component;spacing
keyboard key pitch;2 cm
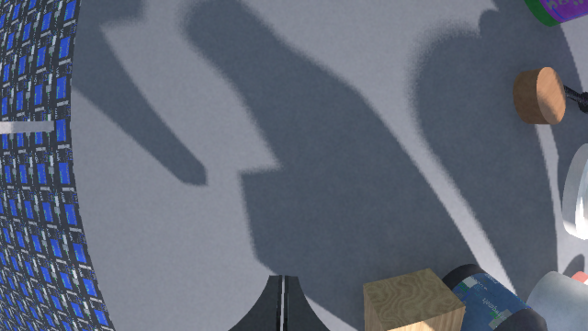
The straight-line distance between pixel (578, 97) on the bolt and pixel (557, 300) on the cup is 17 cm.
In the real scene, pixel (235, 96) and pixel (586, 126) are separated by 30.7 cm, point to point.
